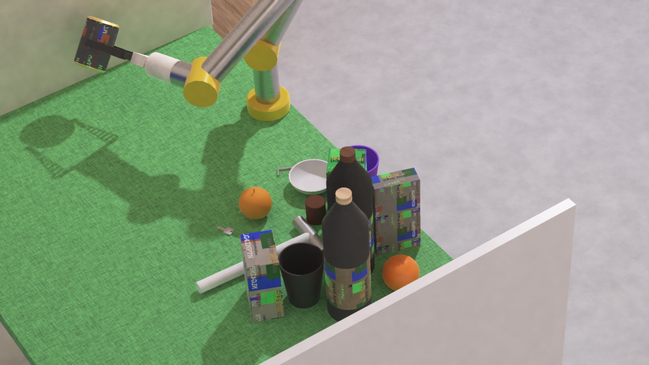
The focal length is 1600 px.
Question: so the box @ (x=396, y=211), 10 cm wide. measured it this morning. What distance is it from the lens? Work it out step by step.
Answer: Real size = 10.0 cm, as given
Endpoints: (373, 212), (420, 210)
Apparent size = √((420 − 373)² + (212 − 210)²) = 47 px
Depth = focal length × real size / apparent size = 1600 × 10.0 / 47 = 340.4 cm
